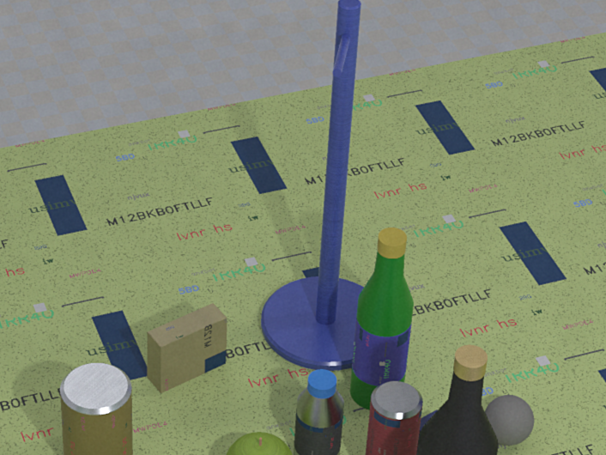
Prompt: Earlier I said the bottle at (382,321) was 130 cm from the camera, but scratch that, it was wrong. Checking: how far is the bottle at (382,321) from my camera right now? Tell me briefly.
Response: About 198 cm.

